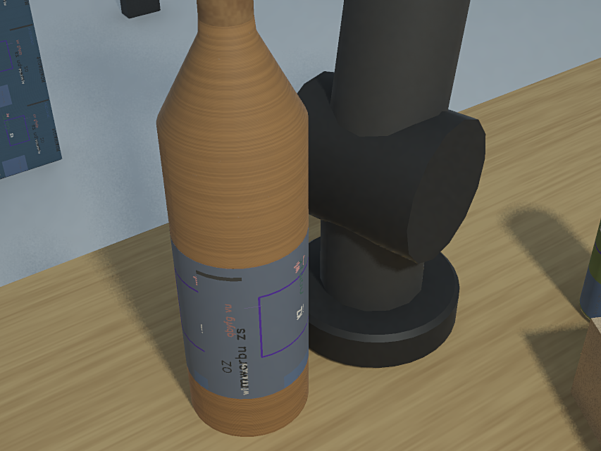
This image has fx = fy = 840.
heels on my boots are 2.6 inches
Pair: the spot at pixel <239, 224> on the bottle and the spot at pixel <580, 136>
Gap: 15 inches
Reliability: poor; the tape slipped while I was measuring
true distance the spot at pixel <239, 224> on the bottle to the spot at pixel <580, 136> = 22 inches
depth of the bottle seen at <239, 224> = 18.8 inches
